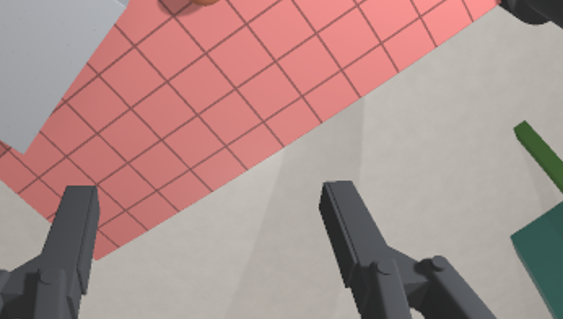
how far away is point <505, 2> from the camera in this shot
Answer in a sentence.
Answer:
Point <505, 2> has a depth from the camera of 46 cm.
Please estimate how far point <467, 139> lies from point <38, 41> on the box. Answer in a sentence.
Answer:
The straight-line distance between point <38, 41> on the box and point <467, 139> is 152.6 cm.
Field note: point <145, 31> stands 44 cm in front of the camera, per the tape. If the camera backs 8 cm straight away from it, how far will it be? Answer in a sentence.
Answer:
That comes to 52 cm.
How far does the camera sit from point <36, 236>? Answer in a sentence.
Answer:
Point <36, 236> sits 165.3 cm from the camera.
